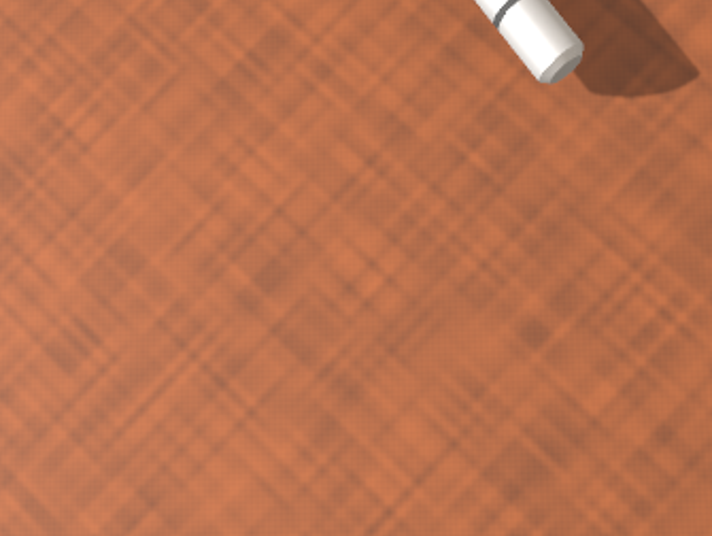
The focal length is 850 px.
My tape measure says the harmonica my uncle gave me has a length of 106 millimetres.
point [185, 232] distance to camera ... 108 millimetres
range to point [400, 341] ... 103 millimetres
